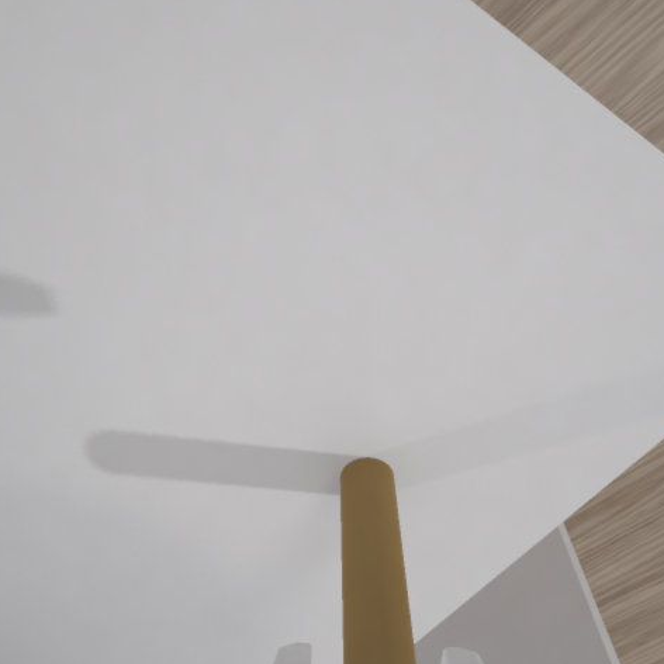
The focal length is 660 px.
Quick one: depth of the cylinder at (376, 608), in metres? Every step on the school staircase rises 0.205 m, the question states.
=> 0.166 m
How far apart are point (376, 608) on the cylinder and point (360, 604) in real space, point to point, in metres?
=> 0.004 m
